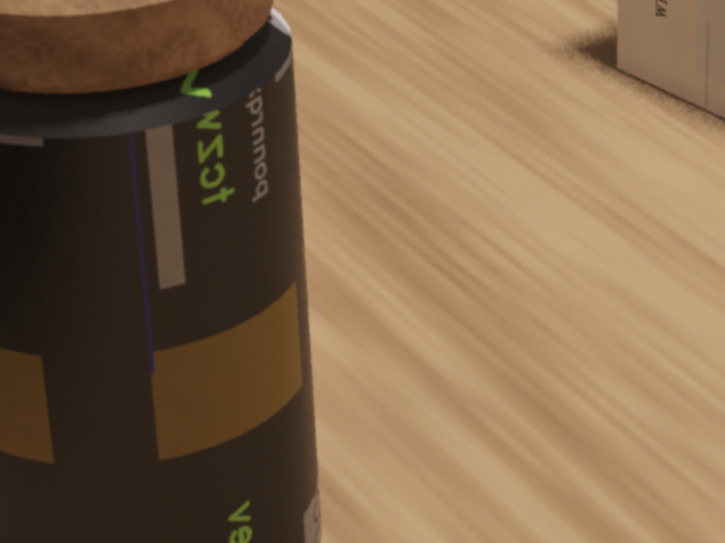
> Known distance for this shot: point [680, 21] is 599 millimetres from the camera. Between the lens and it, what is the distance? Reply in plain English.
It's 599 millimetres away.
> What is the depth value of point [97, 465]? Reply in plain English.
408 millimetres.
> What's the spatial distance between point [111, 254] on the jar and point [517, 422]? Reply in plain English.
124 millimetres
